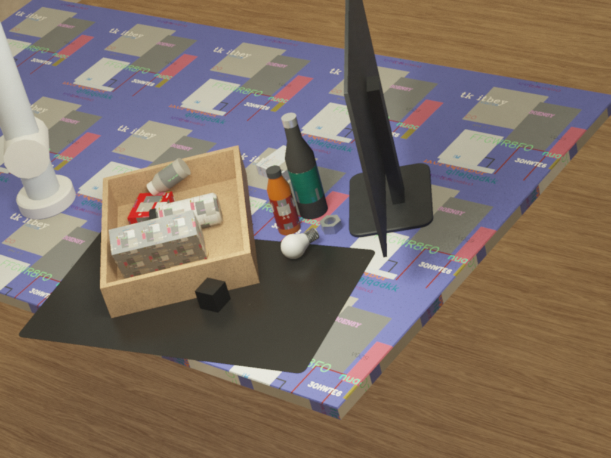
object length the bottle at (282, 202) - 0.15 m
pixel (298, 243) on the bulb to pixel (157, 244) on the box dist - 0.28 m
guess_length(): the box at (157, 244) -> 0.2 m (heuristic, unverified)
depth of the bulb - 3.05 m
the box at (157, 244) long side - 0.18 m
